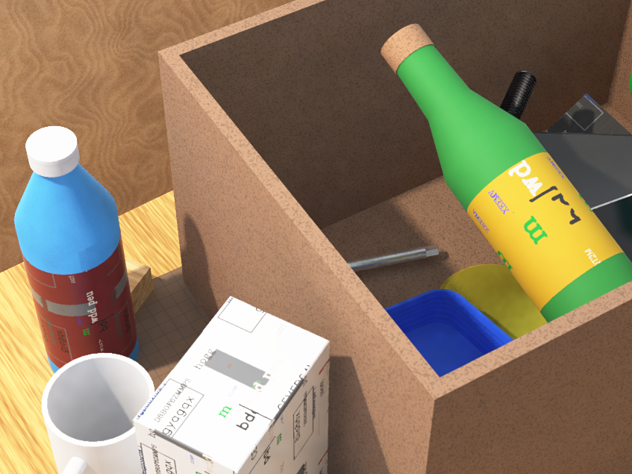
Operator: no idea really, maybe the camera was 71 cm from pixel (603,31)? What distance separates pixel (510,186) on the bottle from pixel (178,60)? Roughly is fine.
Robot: 21 cm.
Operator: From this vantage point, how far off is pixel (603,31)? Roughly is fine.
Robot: 103 cm.
